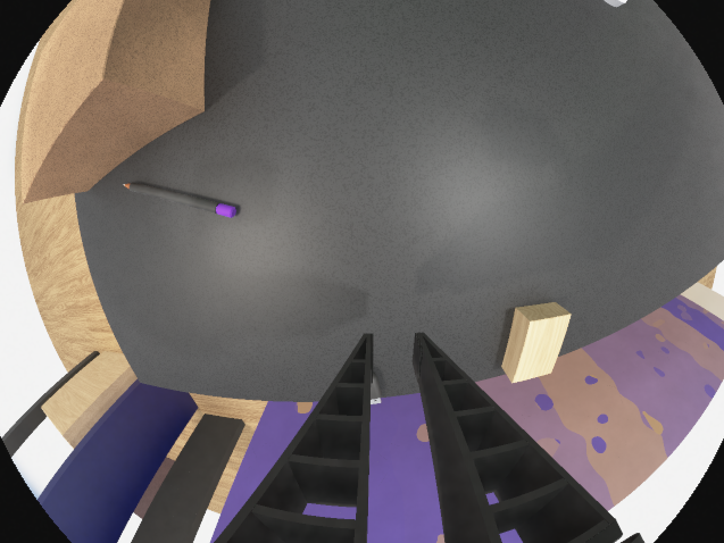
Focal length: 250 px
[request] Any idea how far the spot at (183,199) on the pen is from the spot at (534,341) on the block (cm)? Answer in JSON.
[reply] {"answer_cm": 27.2}
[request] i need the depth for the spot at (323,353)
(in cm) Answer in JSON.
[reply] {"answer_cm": 18}
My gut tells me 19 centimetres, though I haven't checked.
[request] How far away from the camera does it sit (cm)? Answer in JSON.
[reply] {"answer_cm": 18}
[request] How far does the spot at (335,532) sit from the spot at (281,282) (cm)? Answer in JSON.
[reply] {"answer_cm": 15}
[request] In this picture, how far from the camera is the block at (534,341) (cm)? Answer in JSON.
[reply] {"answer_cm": 14.5}
